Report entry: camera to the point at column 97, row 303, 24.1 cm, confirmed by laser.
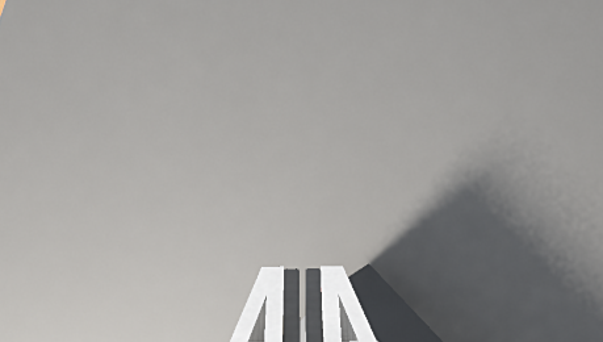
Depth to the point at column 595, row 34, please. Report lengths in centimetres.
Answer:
16.5 cm
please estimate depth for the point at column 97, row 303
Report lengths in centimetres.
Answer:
24.1 cm
